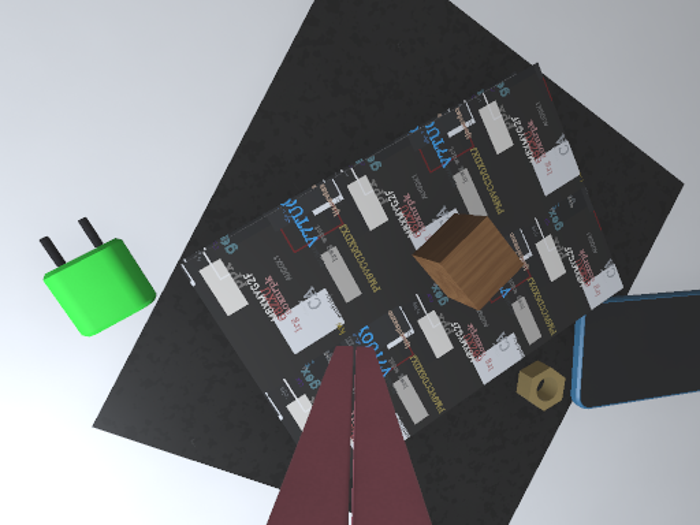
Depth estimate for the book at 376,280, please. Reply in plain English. Its depth is about 26.1 centimeters.
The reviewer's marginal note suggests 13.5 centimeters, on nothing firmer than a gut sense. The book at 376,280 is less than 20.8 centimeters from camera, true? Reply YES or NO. NO
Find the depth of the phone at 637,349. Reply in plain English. 33.7 centimeters from the camera.
